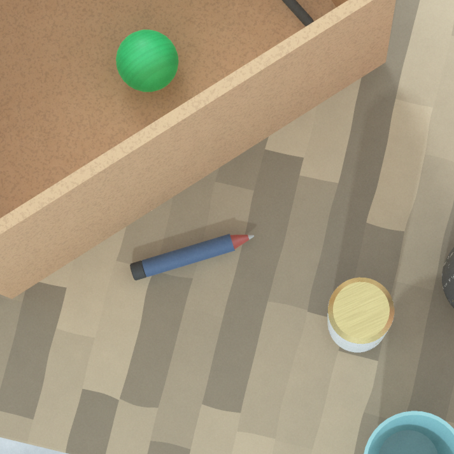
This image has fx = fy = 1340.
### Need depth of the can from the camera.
approximately 41.8 in

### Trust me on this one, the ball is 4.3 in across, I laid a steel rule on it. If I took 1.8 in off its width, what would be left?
2.5 in

